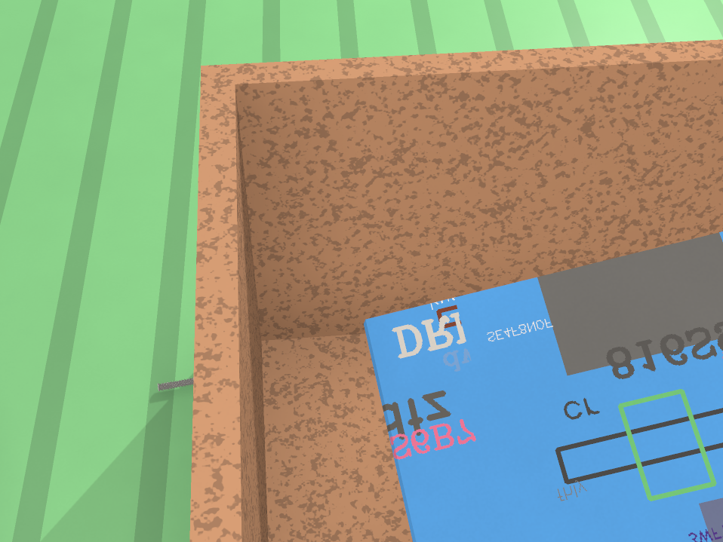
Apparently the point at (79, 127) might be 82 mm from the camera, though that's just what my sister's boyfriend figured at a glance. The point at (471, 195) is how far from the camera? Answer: About 343 mm
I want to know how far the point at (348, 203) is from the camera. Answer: About 341 mm
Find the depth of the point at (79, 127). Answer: About 477 mm
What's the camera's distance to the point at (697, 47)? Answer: About 316 mm
